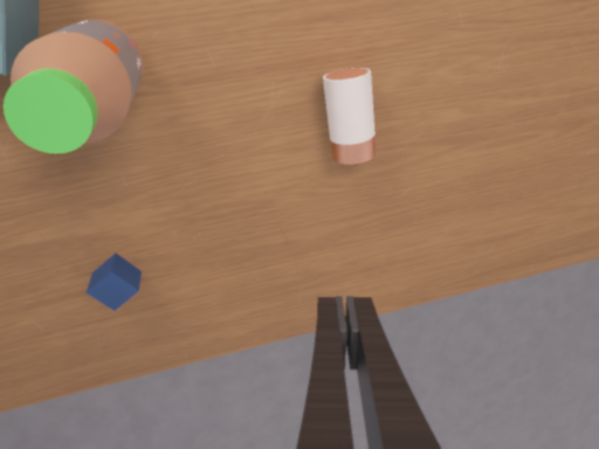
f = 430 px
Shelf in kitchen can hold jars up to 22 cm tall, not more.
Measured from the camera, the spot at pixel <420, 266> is 42 cm away.
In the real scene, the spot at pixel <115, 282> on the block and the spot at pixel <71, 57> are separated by 19 cm, point to point.
